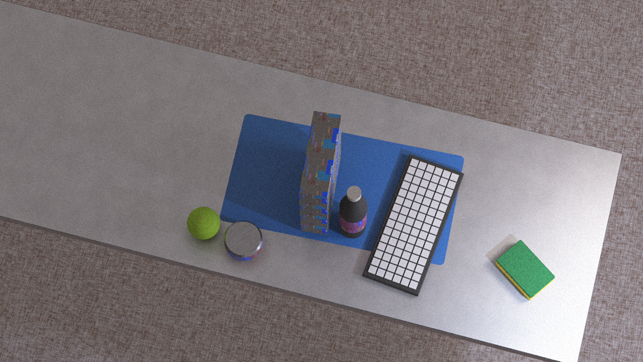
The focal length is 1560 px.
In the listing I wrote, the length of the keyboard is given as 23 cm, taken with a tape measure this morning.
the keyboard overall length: 23 cm
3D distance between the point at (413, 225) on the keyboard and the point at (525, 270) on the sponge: 20 cm
